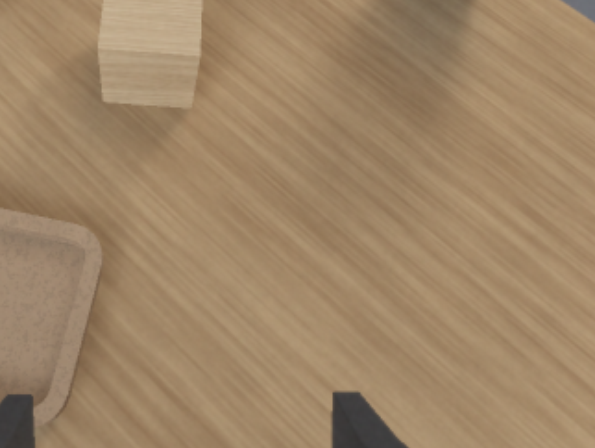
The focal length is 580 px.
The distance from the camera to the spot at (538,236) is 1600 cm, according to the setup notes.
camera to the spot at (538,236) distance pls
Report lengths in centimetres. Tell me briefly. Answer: That 1600 cm doesn't fit this picture. I'd estimate 32.5 cm.
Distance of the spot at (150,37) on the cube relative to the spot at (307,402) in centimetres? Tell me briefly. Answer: Approximately 17.8 cm.
